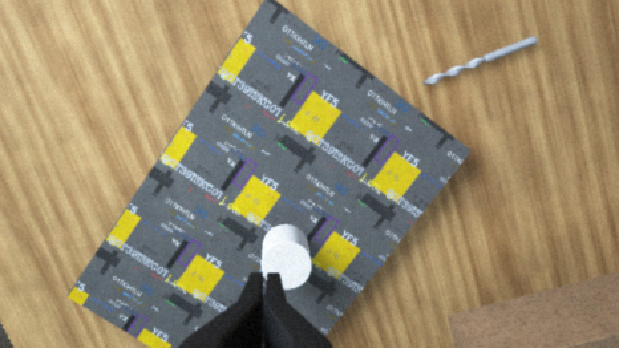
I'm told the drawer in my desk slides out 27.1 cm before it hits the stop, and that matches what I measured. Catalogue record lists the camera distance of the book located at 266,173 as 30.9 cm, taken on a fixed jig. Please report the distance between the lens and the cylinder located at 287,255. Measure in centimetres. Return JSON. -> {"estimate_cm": 28}
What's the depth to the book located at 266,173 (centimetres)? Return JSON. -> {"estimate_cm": 30.9}
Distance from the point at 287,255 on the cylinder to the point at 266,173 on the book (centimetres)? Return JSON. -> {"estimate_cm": 5.9}
